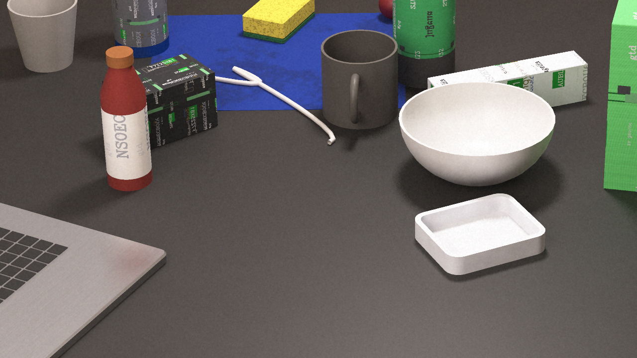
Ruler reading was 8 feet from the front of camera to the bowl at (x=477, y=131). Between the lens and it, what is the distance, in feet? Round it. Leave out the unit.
8
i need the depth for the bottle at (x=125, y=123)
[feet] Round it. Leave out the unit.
8
